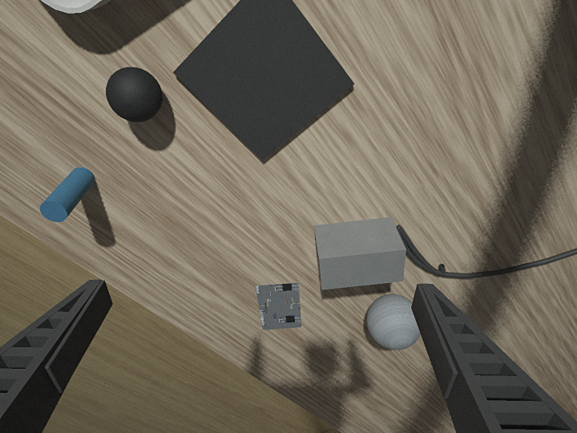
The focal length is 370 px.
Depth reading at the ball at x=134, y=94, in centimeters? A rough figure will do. 28 centimetres
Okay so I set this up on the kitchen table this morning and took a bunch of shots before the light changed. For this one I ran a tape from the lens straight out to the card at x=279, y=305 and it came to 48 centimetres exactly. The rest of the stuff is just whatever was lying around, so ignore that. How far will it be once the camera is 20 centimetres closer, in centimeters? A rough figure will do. 28 centimetres
